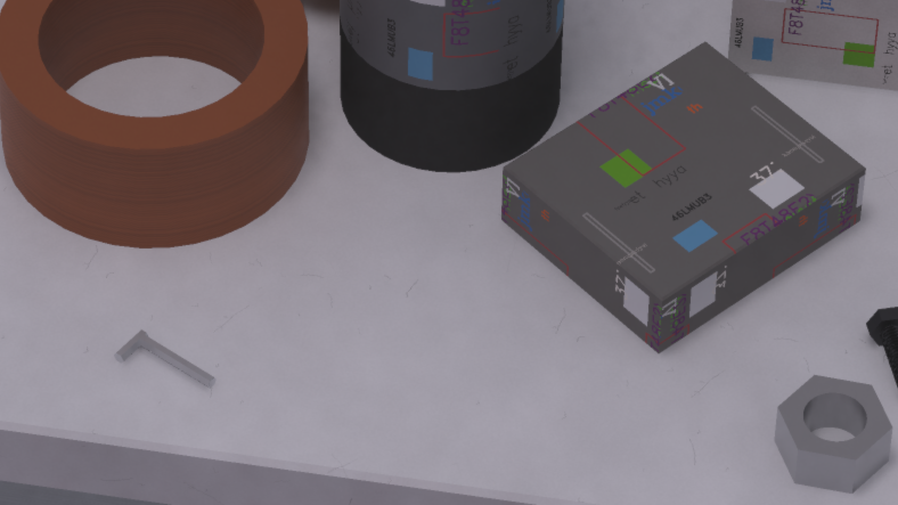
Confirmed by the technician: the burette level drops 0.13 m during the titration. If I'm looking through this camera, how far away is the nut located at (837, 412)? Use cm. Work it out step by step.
Physical size ≈ 3.6 cm
Endpoints: (777, 424), (890, 444)
Apparent size = √((890 − 777)² + (444 − 424)²) = 115 px
Focal length ≈ 4580 px
Distance = focal length × physical size ÷ apparent size = 4580 × 3.6 ÷ 115 = 143.4 cm
